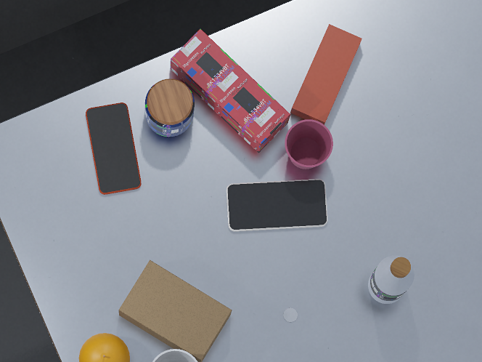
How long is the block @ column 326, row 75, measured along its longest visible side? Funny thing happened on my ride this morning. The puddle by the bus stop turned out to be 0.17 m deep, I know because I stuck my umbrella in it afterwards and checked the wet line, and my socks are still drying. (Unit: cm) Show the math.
Distance from the camera ~ 404.5 cm
Edge pixels: (306, 119), (345, 31)
Size in the image = sqrt((345 - 306)**2 + (119 - 31)**2) = 96 px
Focal length ~ 2510 px
Physical size = distance from the camera * size in the image / focal length = 404.5 * 96 / 2510 = 15.5 cm
